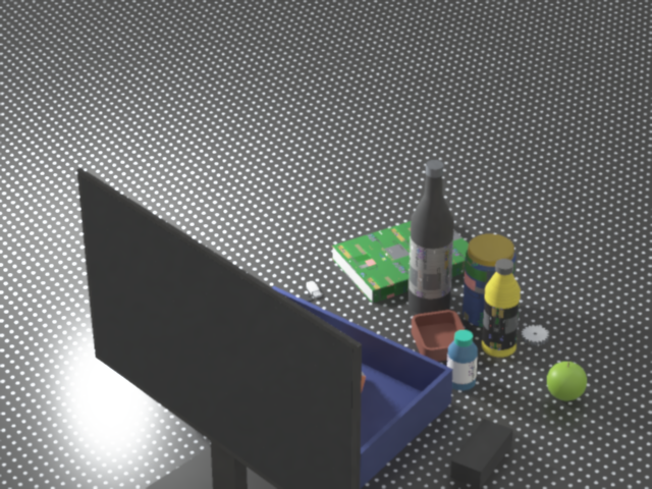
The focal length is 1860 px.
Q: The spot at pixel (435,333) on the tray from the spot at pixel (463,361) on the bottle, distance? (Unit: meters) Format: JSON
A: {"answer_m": 0.17}
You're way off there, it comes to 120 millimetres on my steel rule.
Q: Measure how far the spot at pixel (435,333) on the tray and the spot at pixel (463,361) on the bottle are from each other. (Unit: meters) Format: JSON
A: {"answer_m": 0.12}
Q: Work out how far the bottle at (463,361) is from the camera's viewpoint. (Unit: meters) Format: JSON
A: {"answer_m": 2.24}
